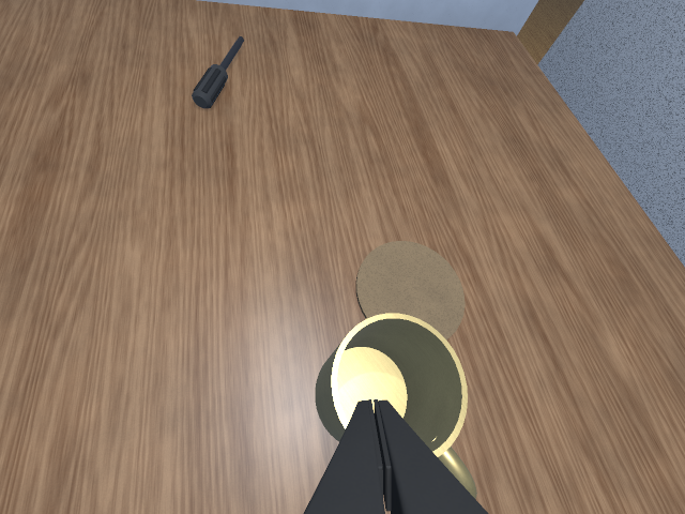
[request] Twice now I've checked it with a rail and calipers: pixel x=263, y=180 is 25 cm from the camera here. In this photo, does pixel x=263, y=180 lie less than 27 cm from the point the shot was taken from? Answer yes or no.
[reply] Yes
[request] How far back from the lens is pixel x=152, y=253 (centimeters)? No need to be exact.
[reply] About 21 cm
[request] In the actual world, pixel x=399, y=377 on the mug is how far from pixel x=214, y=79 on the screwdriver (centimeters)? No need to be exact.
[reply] About 28 cm
